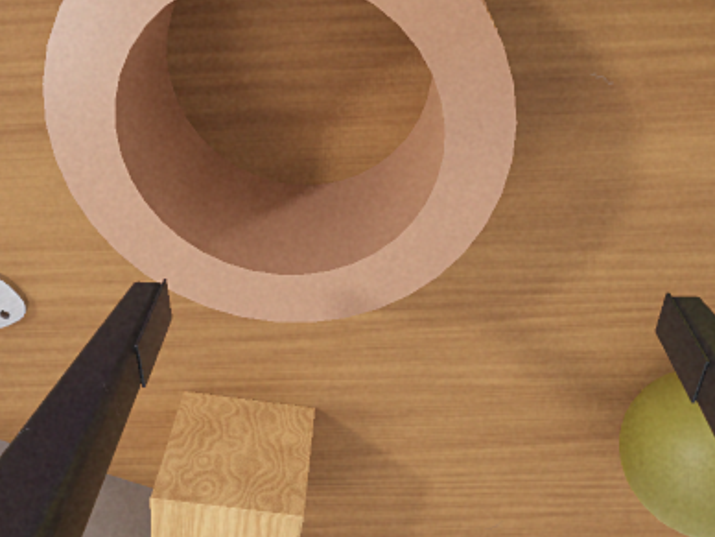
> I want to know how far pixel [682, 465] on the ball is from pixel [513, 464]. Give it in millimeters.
about 82 millimetres
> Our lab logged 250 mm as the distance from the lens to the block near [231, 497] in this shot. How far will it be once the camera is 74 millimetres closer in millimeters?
176 millimetres
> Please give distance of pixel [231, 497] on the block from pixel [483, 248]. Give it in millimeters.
about 120 millimetres
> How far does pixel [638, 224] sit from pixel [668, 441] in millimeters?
about 71 millimetres
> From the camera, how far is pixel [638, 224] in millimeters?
about 237 millimetres
